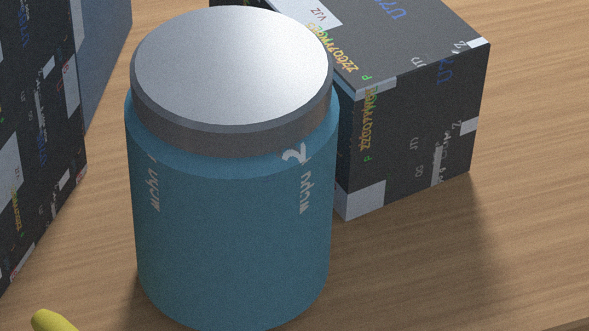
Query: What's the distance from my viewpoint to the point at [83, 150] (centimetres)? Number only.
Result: 54
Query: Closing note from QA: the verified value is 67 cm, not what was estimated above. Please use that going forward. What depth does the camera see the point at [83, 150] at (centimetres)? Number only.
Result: 67
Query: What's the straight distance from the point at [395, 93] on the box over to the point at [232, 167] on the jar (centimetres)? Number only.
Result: 12
